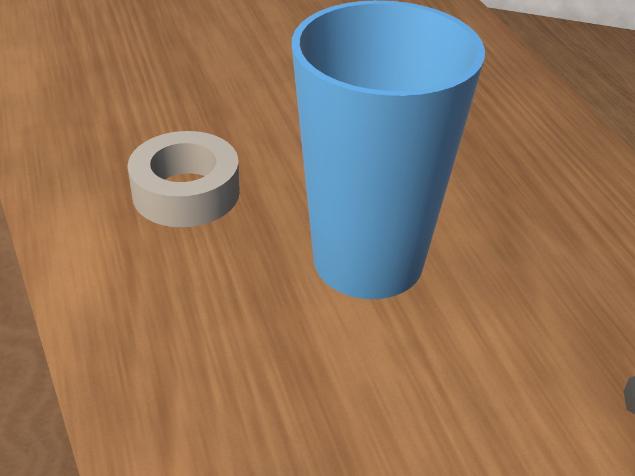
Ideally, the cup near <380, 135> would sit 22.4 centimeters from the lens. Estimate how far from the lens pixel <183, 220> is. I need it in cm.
Approximately 40.1 centimetres
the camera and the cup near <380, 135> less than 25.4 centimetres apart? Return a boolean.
False
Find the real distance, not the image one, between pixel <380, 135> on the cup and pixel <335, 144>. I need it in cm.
Approximately 1.9 centimetres
